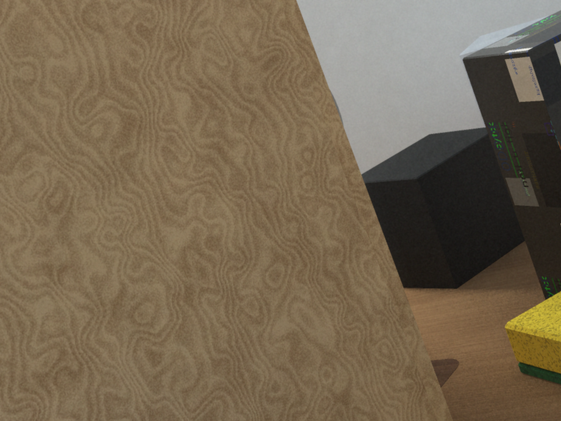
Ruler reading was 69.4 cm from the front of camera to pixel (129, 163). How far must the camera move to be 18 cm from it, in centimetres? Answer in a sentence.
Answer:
Going by the figure you gave, it's 51.4 cm.
